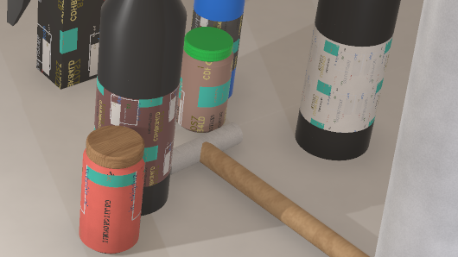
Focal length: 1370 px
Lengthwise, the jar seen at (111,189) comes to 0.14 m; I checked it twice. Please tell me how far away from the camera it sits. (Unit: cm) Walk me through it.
True span = 14.0 cm (given)
Edges: (106, 253), (117, 125)
Apparent span = √((117 - 106)² + (253 - 125)²) = 128 px
Distance = focal length × true span / apparent span = 1370 × 14.0 / 128 = 149.8 cm
